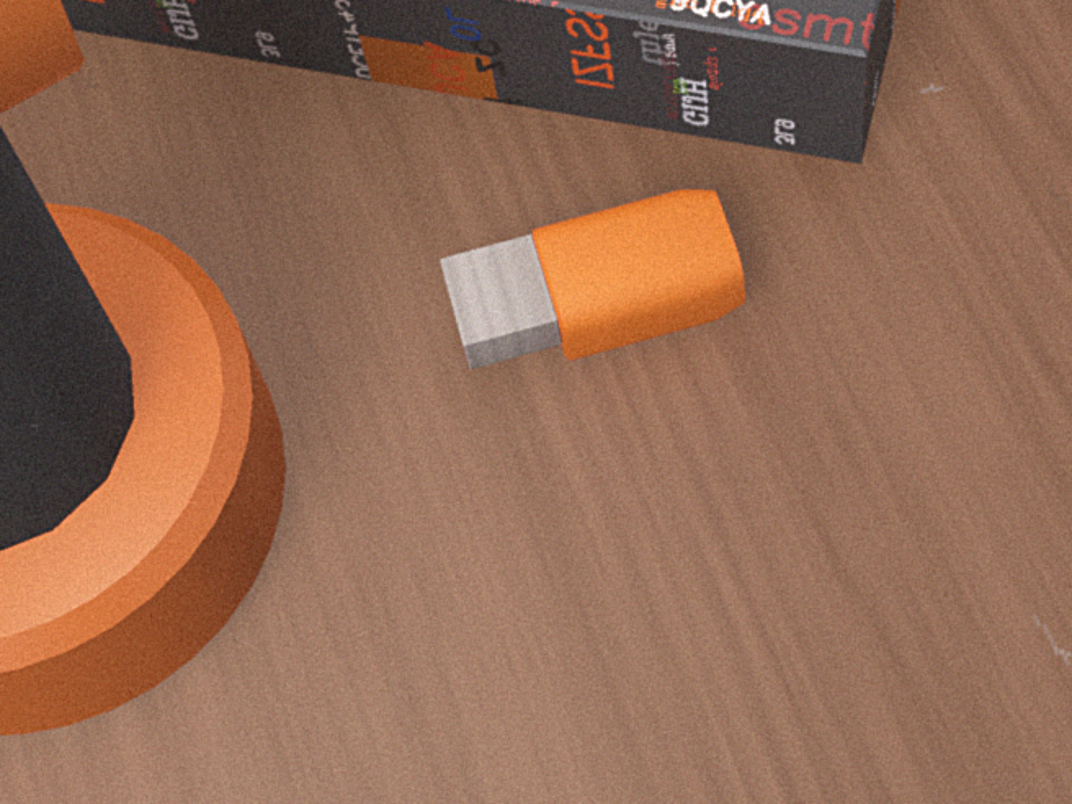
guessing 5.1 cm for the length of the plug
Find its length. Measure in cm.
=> 5.2
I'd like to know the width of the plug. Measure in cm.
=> 2.4
